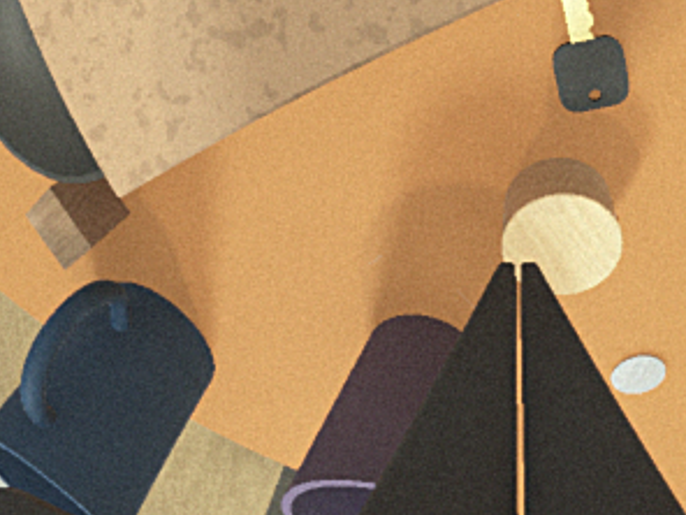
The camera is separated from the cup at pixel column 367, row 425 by 17 cm.
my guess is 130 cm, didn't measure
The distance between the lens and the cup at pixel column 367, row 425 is 17 cm.
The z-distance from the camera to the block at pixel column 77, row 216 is 21.8 cm.
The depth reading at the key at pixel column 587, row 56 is 14.3 cm.
